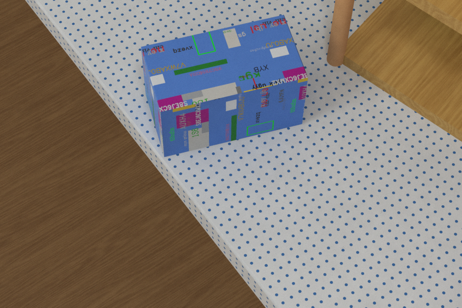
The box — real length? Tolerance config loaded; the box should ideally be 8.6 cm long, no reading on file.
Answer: 13.8 cm
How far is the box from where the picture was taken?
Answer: 91.6 cm
